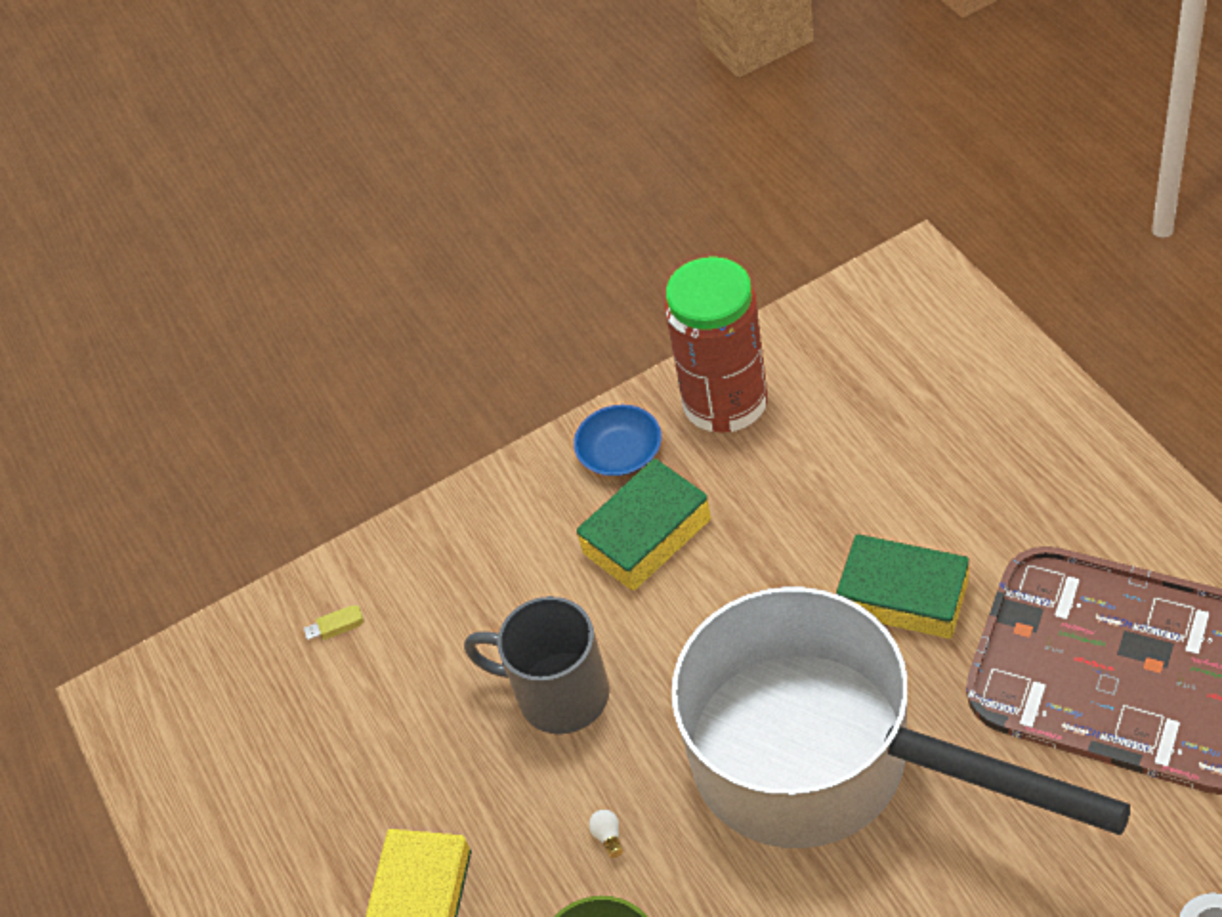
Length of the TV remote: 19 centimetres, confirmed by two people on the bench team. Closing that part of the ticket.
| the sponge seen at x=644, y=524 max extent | 10 centimetres |
